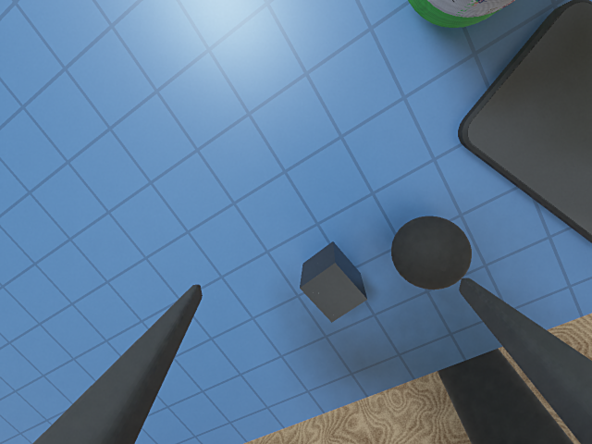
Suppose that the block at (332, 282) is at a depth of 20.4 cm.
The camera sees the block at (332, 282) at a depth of 20.4 cm.
